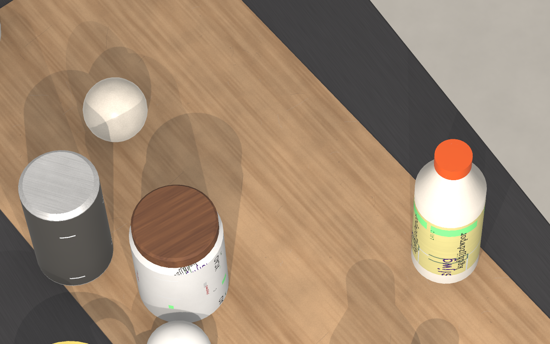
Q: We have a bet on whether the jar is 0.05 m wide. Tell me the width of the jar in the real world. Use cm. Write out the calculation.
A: Distance from the camera: about 166.6 cm
Edge pixels: (133, 259), (224, 248)
Apparent size = sqrt((224 - 133)^2 + (259 - 248)^2) = 92 px
Focal length: about 2060 px
True size = distance from the camera * apparent size / focal length = 166.6 * 92 / 2060 = 7.4 cm
